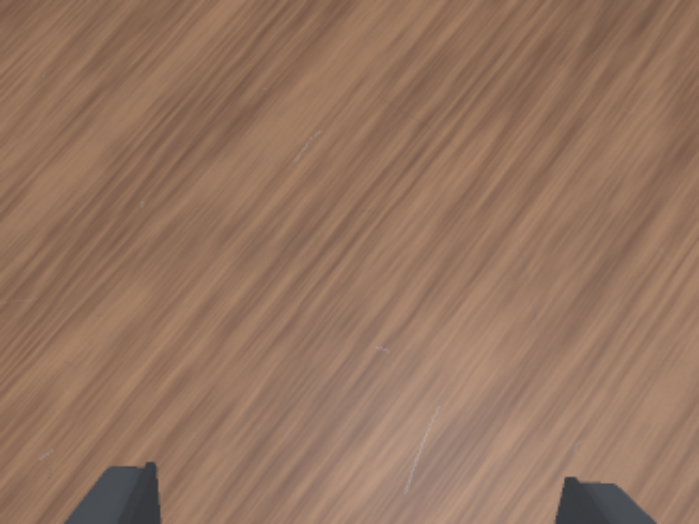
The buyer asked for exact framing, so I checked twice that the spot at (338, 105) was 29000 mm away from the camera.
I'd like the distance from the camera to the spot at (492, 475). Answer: 165 mm
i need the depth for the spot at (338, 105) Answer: 29000 mm can't be right. It looks like about 215 mm.
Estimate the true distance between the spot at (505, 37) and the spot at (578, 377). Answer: 133 mm
